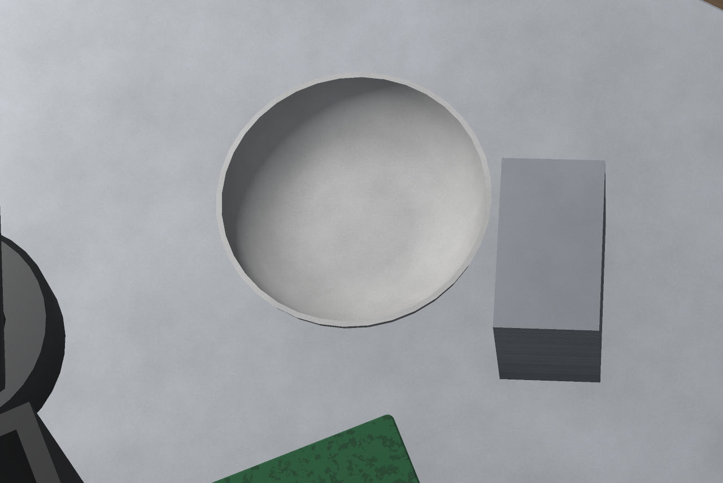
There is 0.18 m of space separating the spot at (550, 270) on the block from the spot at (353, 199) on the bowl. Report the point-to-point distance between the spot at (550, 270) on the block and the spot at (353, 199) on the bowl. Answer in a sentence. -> A string stretched from the spot at (550, 270) on the block to the spot at (353, 199) on the bowl would measure 0.18 m.
